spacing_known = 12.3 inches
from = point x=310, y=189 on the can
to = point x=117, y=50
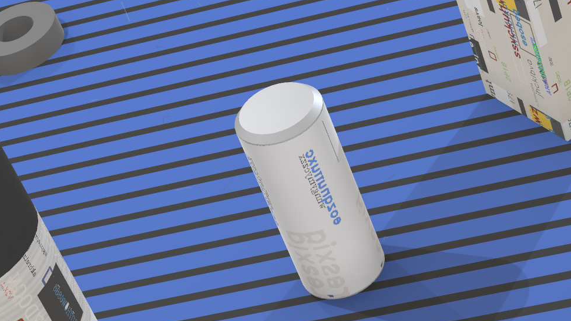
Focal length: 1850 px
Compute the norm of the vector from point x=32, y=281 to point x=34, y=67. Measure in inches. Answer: 14.3 inches
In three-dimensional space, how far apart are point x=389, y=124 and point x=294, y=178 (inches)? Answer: 6.1 inches
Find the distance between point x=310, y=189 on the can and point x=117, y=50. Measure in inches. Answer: 12.3 inches
